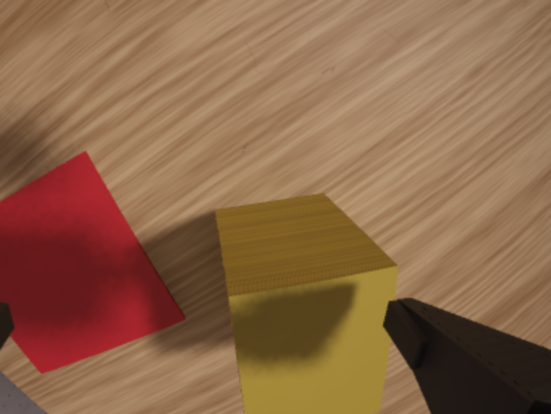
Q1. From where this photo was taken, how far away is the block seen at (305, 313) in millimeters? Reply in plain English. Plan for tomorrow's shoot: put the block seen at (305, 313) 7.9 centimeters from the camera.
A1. It's 98 millimetres away.

